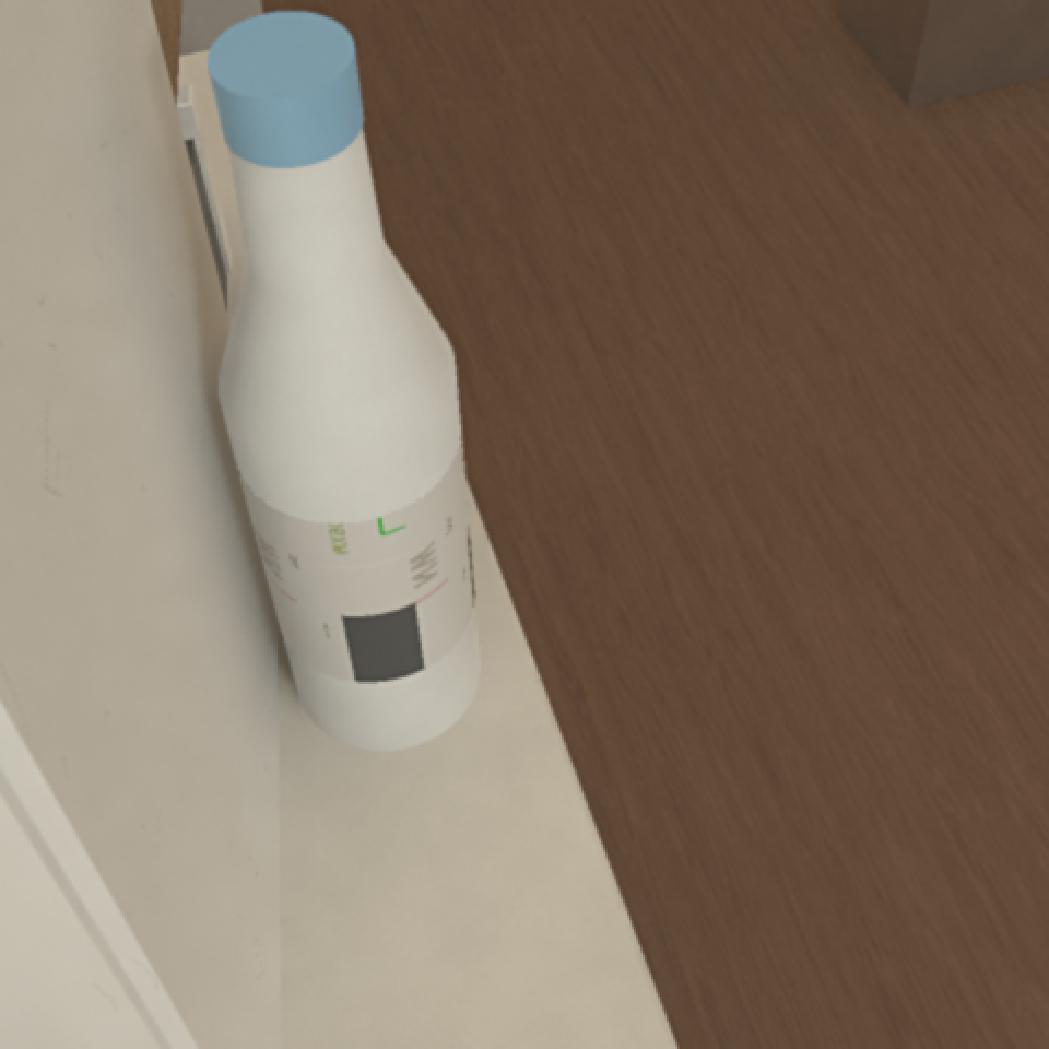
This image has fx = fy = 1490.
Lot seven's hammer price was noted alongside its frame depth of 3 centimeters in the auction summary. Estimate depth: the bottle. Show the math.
True size: about 5.7 cm
Endpoints: (224, 409), (451, 352)
Apparent size = sqrt((451 - 224)^2 + (409 - 352)^2) = 234 px
Distance from the camera = focal length * true size / apparent size = 1490 * 5.7 / 234 = 36.3 cm
